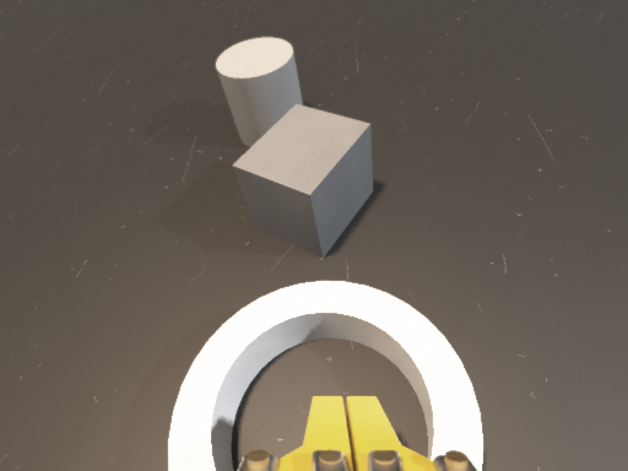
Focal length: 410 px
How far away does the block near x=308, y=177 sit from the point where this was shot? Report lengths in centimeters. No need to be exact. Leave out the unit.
18

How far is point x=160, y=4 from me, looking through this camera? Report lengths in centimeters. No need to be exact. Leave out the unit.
47

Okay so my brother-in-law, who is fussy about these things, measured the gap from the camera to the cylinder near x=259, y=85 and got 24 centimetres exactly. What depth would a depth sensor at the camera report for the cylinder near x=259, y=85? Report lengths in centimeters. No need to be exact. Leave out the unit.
24

